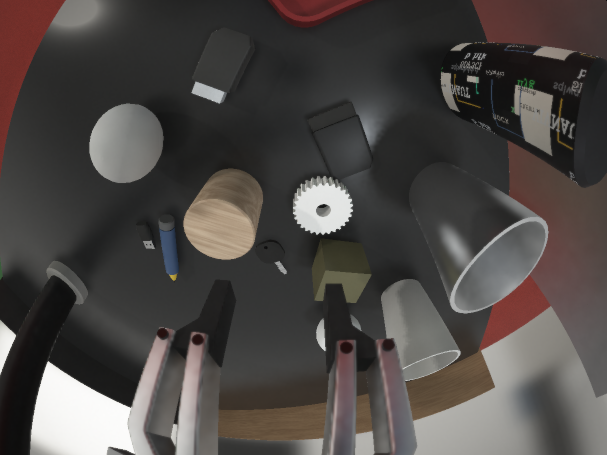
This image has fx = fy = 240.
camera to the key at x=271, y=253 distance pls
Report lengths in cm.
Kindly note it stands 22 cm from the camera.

22

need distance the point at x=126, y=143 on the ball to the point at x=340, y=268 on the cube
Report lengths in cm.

17.7

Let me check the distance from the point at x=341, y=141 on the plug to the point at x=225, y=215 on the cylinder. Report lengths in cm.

9.2

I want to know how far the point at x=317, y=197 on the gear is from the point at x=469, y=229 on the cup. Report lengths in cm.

10.7

